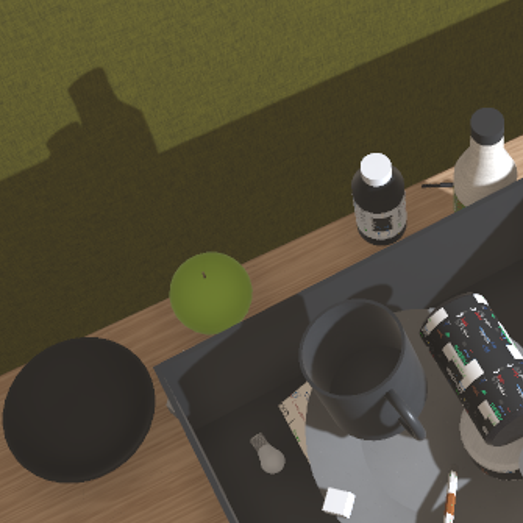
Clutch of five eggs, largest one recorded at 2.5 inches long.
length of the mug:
5 inches
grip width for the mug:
3 inches
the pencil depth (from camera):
46 inches
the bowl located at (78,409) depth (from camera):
52 inches
